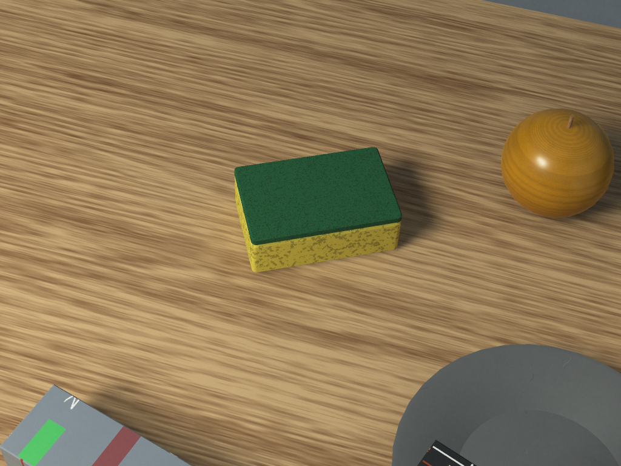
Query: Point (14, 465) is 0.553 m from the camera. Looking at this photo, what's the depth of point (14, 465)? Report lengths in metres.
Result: 0.553 m
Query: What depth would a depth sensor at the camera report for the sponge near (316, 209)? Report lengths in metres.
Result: approximately 0.654 m
